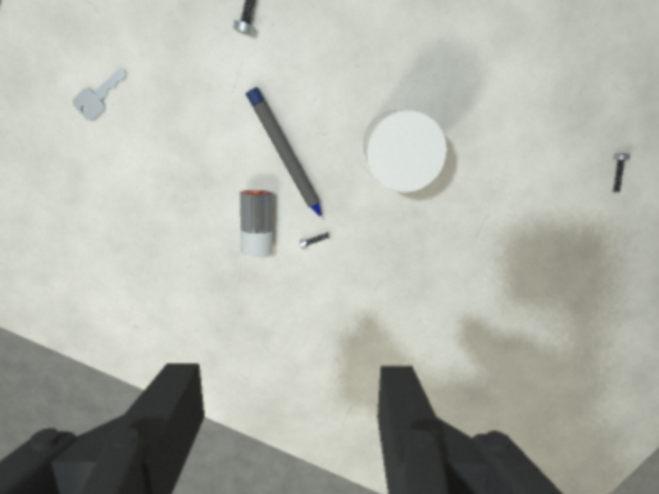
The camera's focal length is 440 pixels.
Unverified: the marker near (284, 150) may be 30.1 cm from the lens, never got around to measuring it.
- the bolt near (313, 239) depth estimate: 36.9 cm.
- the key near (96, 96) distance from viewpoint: 34.5 cm.
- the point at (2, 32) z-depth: 33.8 cm.
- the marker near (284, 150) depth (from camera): 34.4 cm.
